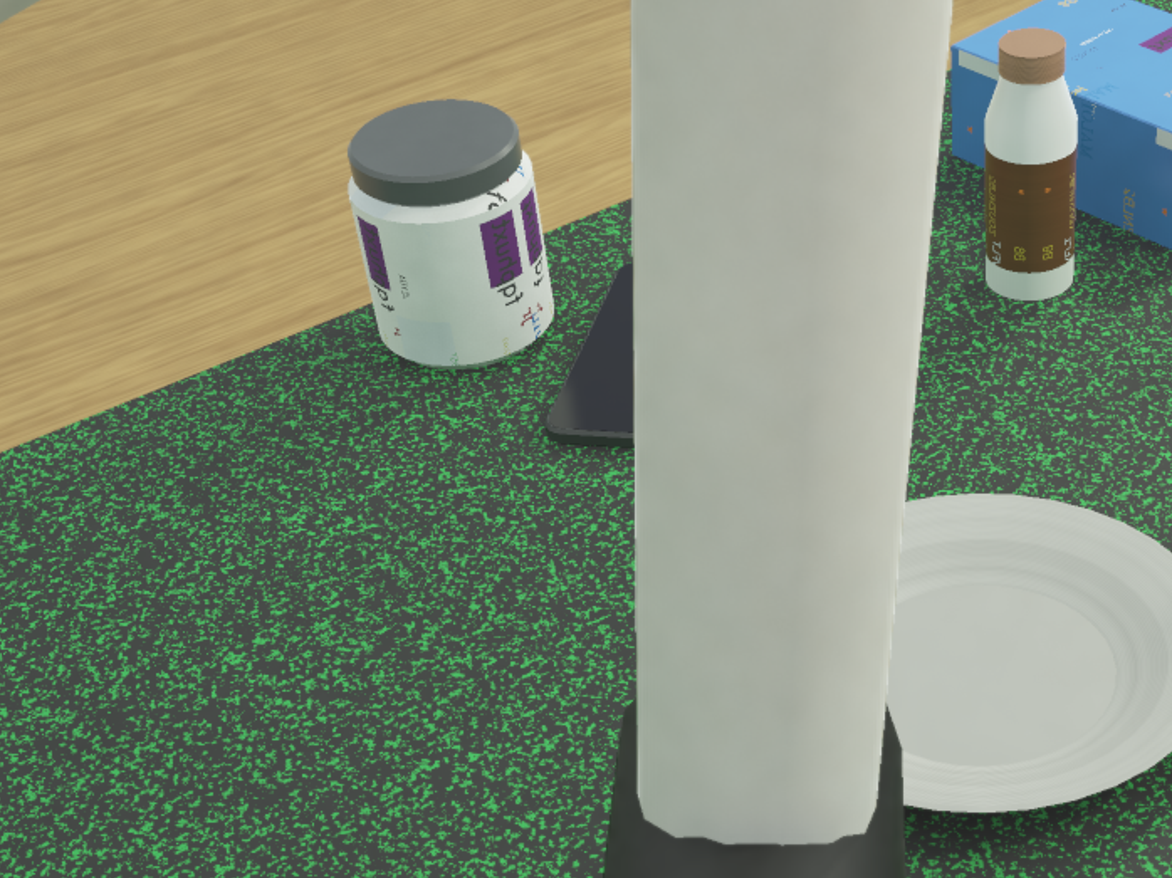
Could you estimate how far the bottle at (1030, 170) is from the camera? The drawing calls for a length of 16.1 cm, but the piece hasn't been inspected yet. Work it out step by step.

True size ≈ 12.5 cm
Endpoints: (1031, 29), (1031, 299)
Size in the image = 299 − 29 = 270 px
Focal length ≈ 2140 px
Depth = focal length × true size / size in the image = 2140 × 12.5 / 270 = 99.1 cm
